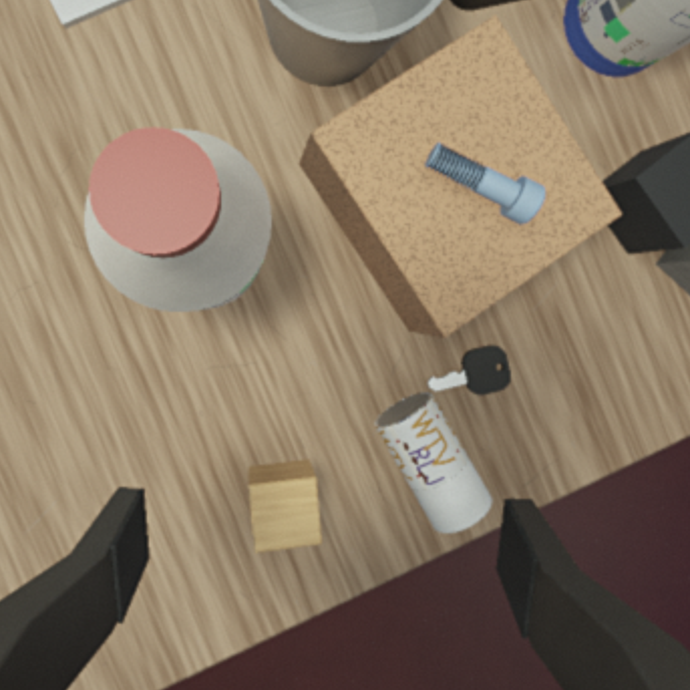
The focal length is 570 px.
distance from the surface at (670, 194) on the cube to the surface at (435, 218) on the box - 126 millimetres.
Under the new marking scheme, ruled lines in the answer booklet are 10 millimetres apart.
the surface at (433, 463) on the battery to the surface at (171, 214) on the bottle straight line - 195 millimetres.
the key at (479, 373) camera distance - 316 millimetres.
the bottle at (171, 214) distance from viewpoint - 130 millimetres.
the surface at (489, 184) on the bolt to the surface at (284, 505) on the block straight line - 171 millimetres.
